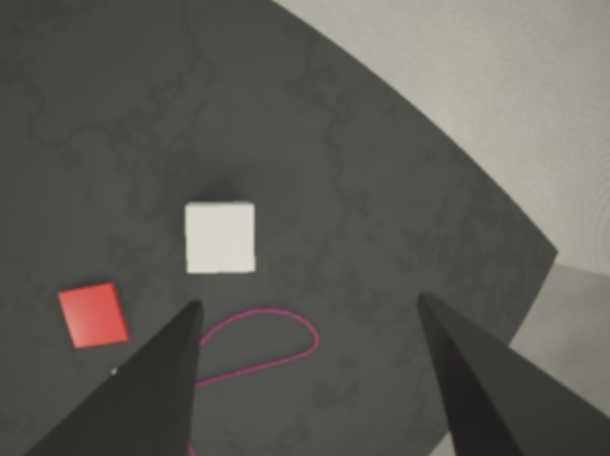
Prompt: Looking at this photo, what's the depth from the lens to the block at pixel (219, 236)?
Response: roughly 276 millimetres

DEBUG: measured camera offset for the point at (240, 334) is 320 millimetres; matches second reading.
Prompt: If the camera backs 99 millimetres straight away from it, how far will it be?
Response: 419 millimetres

